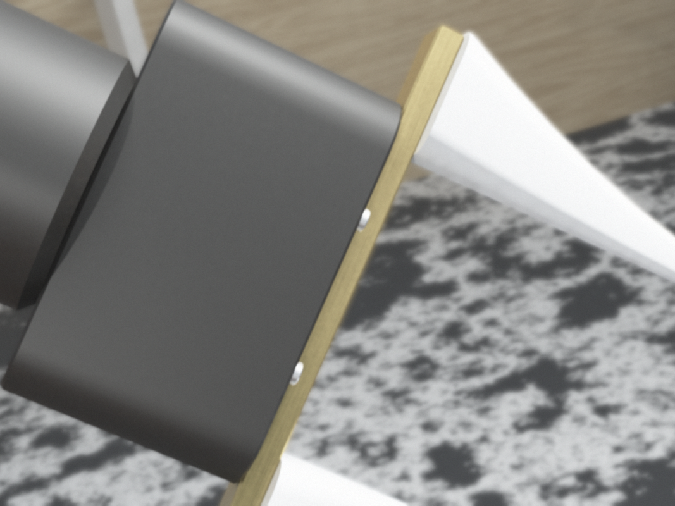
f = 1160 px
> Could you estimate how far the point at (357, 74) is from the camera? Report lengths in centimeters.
336.8 cm from the camera.
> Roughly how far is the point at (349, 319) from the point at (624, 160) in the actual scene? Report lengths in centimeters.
Around 105.5 cm, point to point.
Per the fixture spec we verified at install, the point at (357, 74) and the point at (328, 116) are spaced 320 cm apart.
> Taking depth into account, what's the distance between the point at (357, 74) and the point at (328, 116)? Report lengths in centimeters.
320 cm
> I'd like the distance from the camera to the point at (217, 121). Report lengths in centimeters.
Depth: 23 cm.
